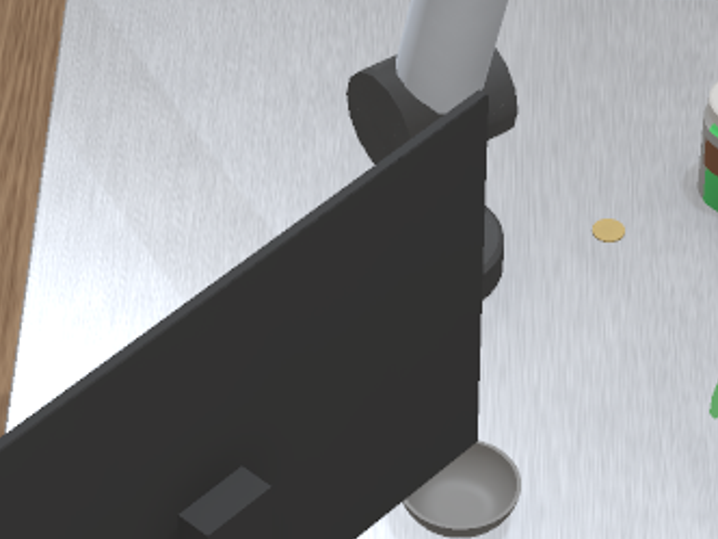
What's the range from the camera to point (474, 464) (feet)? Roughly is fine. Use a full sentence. The range from the camera to point (474, 464) is 9 feet.
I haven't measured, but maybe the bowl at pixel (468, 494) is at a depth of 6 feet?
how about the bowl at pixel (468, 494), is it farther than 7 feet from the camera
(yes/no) Yes.
